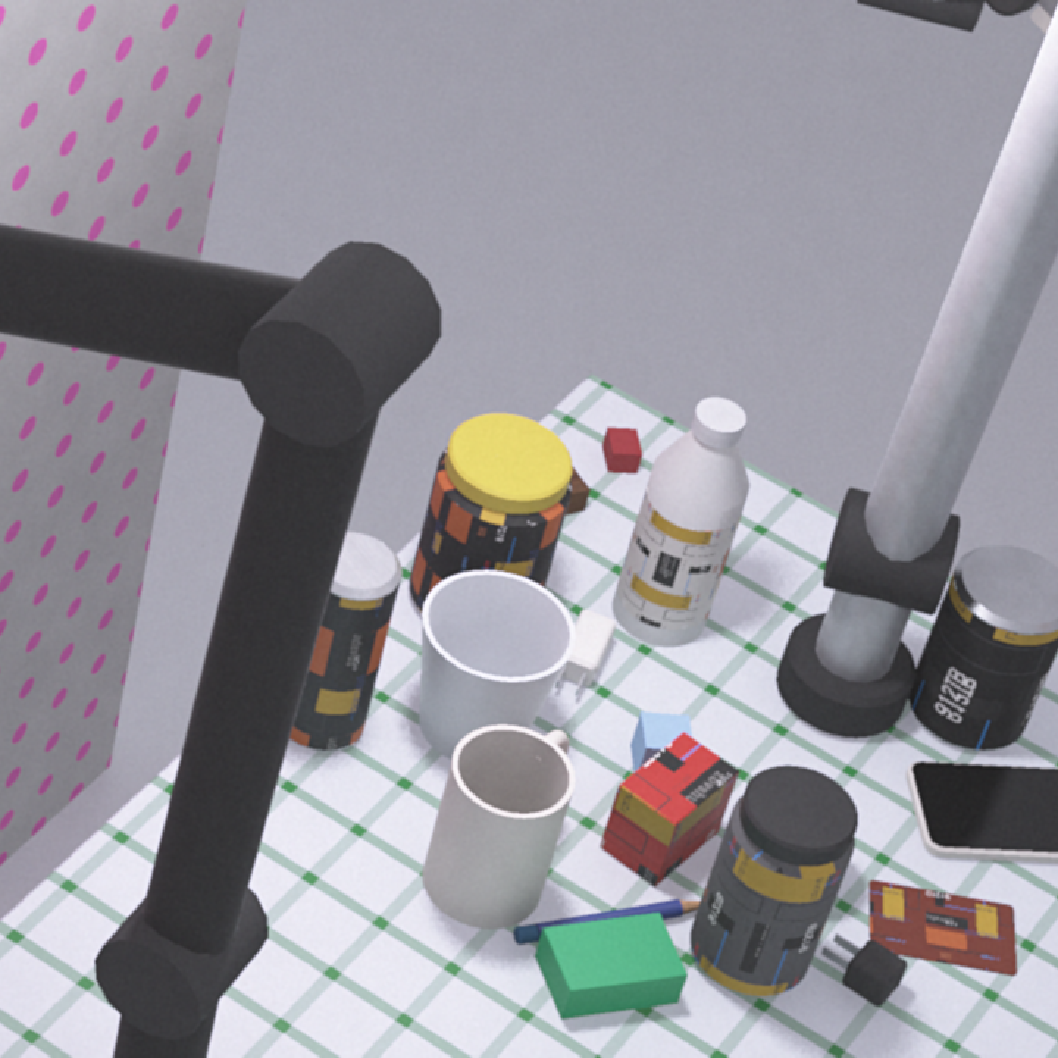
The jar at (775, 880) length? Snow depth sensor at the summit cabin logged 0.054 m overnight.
0.14 m
